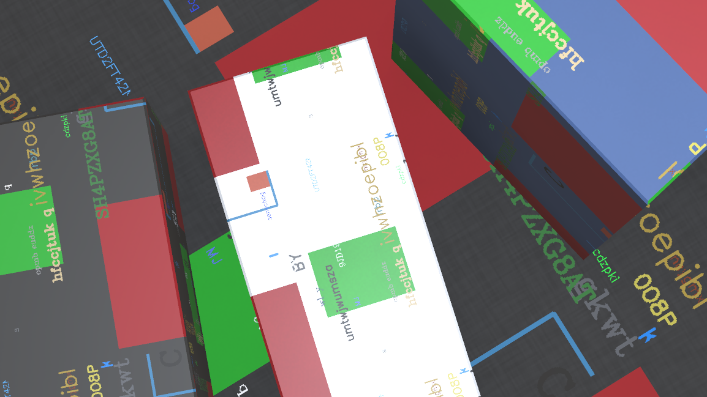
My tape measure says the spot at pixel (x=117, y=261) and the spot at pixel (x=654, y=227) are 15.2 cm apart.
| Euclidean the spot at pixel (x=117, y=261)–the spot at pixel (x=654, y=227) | 15.2 cm |
